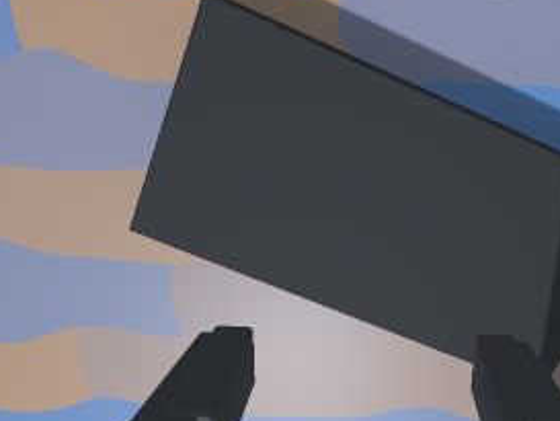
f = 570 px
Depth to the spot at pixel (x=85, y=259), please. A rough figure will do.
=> 24 centimeters, roughly.
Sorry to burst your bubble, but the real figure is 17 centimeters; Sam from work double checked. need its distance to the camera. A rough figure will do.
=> The camera is 17 centimeters from the spot at pixel (x=85, y=259).
